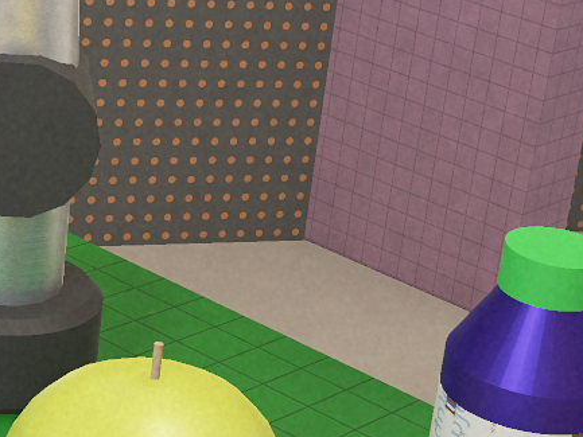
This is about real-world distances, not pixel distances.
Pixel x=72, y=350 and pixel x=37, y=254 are 3.4 cm apart.
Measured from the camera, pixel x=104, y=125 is 311.2 cm away.
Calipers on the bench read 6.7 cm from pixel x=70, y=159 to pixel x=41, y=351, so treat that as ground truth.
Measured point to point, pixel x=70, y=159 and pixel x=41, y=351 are 6.7 cm apart.
